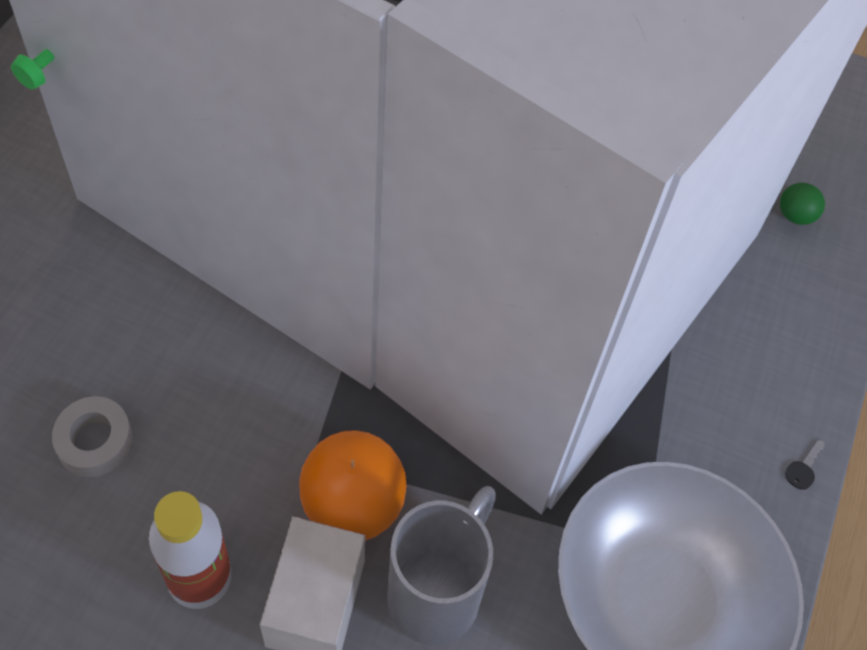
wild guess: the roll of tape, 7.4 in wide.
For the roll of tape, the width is 2.3 in.
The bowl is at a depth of 33.4 in.
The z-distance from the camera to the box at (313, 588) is 30.7 in.
